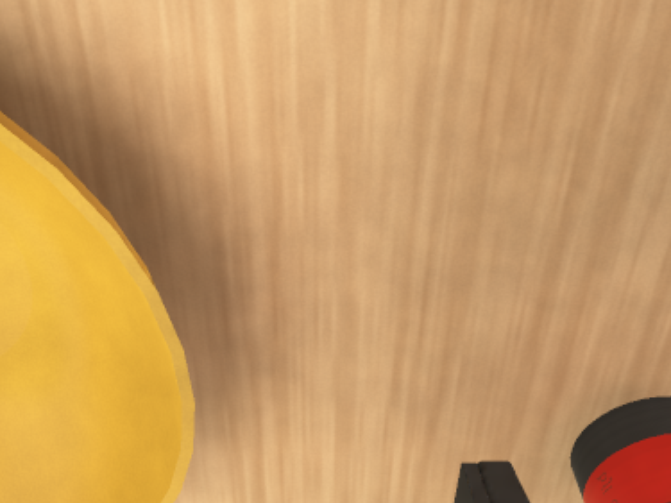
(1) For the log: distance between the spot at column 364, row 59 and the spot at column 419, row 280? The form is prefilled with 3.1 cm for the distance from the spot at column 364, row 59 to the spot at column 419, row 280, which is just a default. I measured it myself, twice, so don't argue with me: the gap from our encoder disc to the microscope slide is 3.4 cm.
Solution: 6.7 cm
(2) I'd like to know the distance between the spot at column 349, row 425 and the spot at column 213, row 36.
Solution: 13.5 cm
